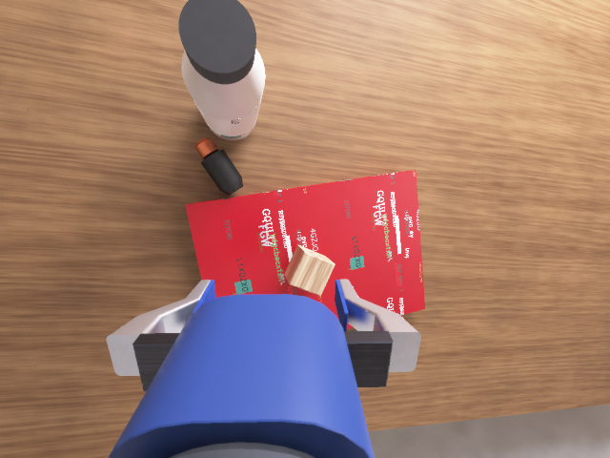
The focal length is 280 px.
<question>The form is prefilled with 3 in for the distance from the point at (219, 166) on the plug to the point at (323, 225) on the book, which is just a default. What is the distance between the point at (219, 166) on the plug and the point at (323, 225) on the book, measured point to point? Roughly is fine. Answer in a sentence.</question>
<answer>The direct distance between the point at (219, 166) on the plug and the point at (323, 225) on the book works out to 4 in.</answer>
